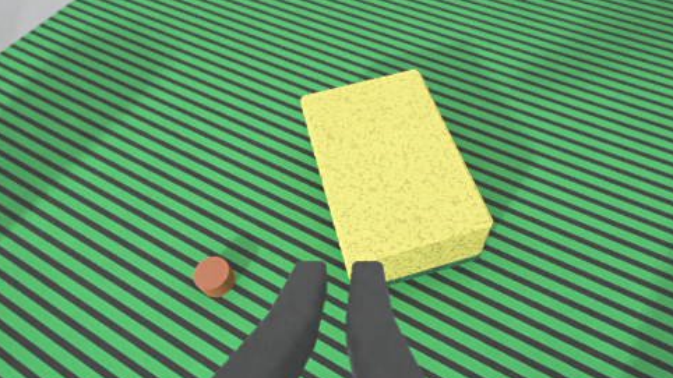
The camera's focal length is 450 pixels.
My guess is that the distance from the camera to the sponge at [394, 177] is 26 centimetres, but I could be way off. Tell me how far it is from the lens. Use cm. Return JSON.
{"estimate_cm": 21.5}

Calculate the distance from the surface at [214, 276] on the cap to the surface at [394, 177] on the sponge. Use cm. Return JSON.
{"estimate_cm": 10.3}

